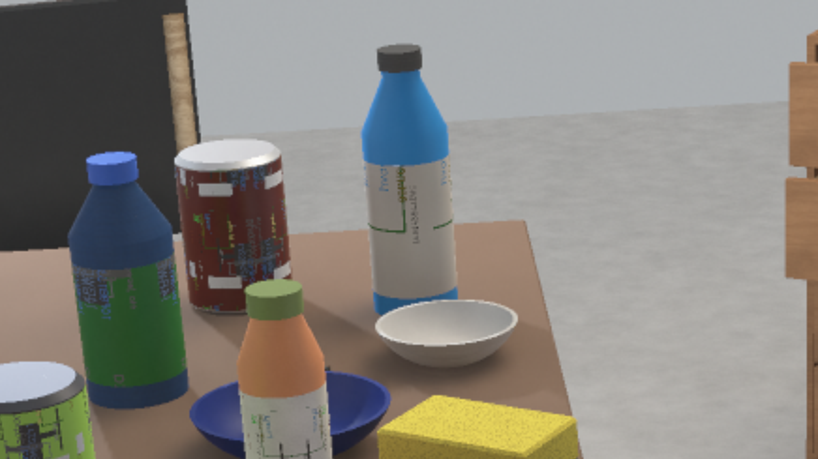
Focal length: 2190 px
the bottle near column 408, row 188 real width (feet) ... 0.2
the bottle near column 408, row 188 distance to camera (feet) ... 4.8
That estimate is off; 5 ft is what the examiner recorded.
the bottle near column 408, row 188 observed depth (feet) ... 5
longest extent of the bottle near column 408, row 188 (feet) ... 0.6
